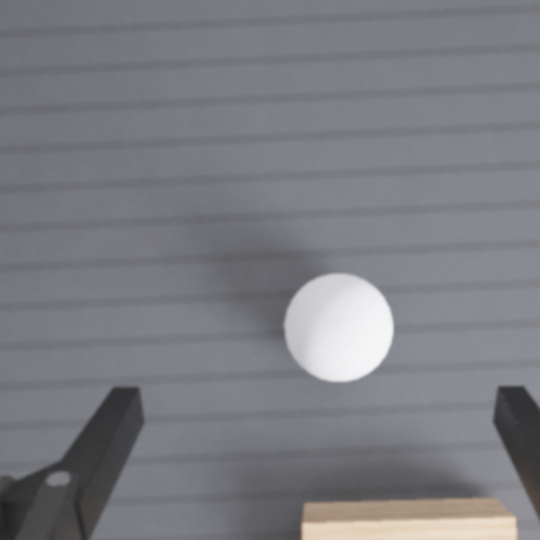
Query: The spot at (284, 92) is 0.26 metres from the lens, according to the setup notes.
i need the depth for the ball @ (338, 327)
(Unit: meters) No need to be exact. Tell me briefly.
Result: 0.21 metres from the camera.
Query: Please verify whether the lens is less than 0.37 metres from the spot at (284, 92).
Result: Yes.
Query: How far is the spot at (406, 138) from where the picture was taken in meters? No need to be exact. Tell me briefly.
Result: 0.25 metres from the camera.
